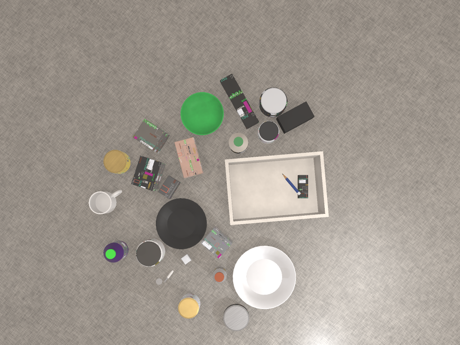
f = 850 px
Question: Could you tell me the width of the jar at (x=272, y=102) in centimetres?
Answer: 9 centimetres

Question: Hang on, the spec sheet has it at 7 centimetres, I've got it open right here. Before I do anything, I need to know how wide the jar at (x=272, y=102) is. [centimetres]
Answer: 7 centimetres

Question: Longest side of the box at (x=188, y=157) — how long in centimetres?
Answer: 9 centimetres

